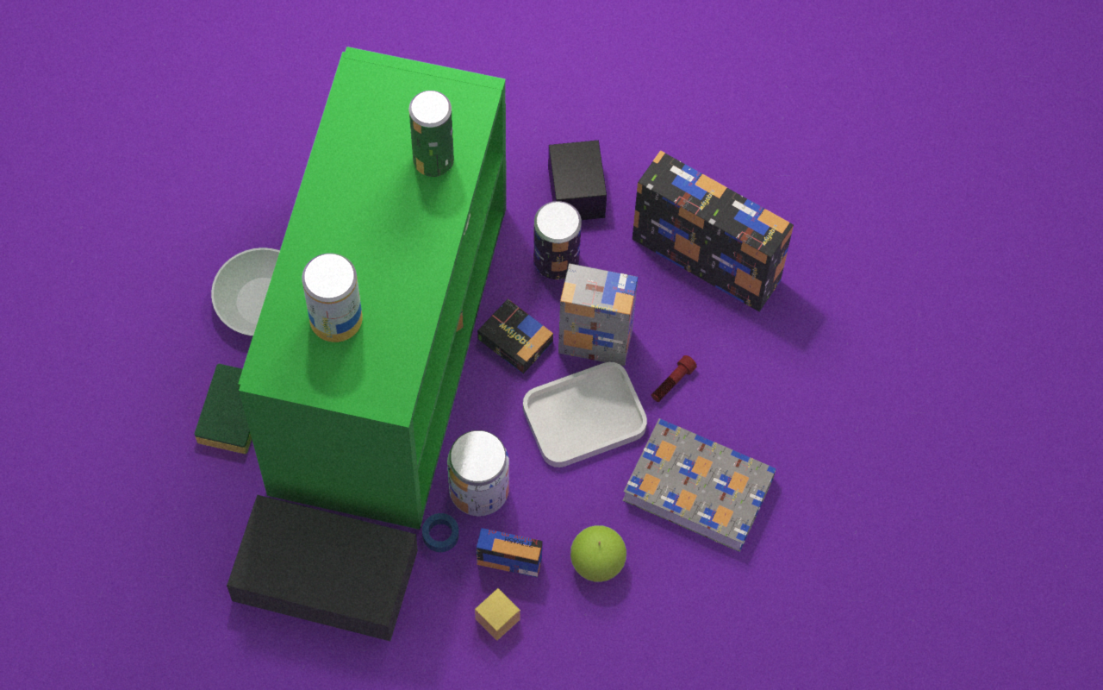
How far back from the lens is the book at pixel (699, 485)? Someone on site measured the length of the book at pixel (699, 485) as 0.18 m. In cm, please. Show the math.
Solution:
Real span = 18.0 cm (as stated)
Edge pixels: (640, 458), (758, 510)
Span in pixels = sqrt((758 - 640)^2 + (510 - 458)^2) = 129 px
Focal length ≈ 2300 px
Distance from the camera = focal length * real span / span in pixels = 2300 * 18.0 / 129 = 320.9 cm
